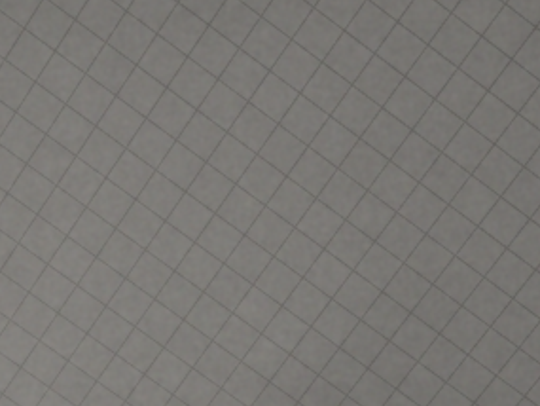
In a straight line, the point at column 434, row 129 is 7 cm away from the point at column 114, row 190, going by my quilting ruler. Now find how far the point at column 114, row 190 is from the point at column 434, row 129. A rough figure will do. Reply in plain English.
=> The vector from the point at column 434, row 129 to the point at column 114, row 190 has a length of 7 cm.
